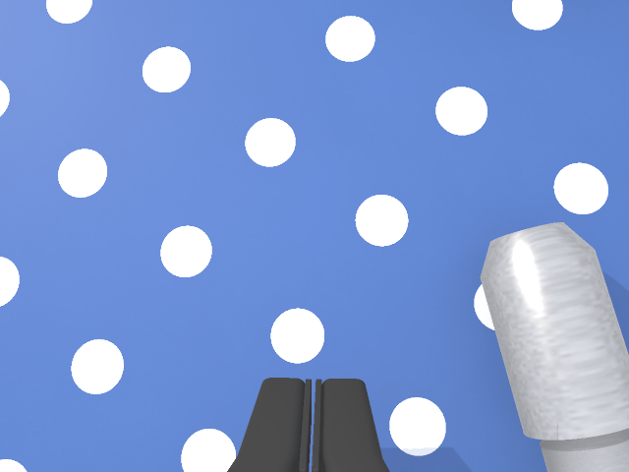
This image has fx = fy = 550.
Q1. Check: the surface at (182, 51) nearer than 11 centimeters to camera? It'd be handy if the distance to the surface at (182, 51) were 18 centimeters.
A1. No

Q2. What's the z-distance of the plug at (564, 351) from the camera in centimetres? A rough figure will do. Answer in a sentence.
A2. The plug at (564, 351) sits 10 centimeters from the camera.

